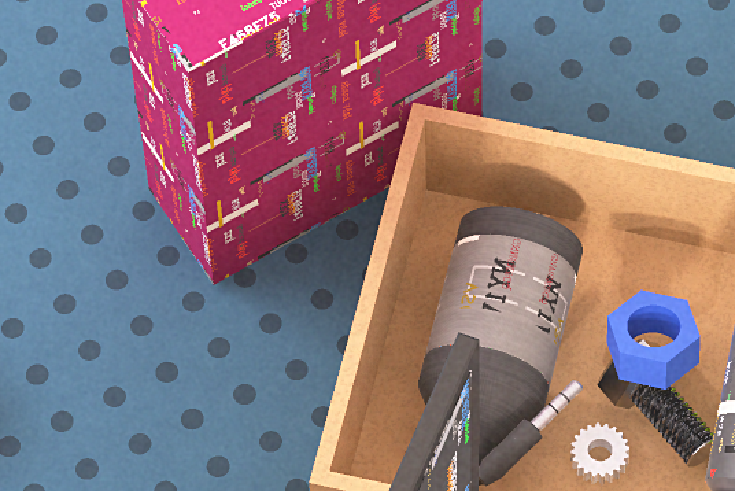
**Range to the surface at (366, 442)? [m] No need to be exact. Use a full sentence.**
In camera coordinates, the surface at (366, 442) has a depth of 2 metres.

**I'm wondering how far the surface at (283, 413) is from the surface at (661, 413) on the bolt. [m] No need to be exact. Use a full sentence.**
Taking depth into account, the surface at (661, 413) on the bolt and the surface at (283, 413) are 0.2 metres apart.

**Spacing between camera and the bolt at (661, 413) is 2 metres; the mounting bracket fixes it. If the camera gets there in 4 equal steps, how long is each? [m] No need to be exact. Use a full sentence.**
That comes to 0.5 metres.

